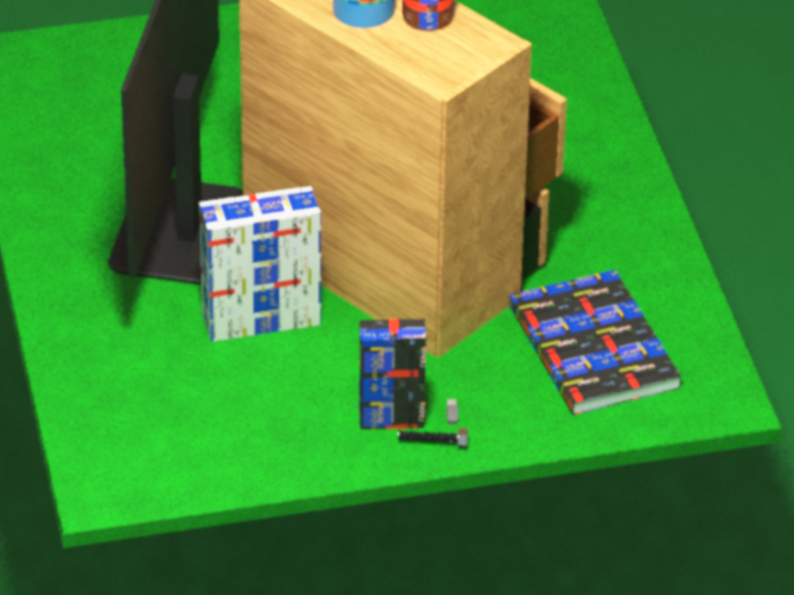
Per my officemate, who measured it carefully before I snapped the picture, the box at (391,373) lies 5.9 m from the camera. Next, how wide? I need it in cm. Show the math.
Depth: about 590.0 cm (as stated)
Edge pixels: (359, 373), (424, 373)
Span in pixels = 424 - 359 = 65 px
Focal length: about 3820 px
Physical span = depth * span in pixels / focal length = 590.0 * 65 / 3820 = 10.0 cm
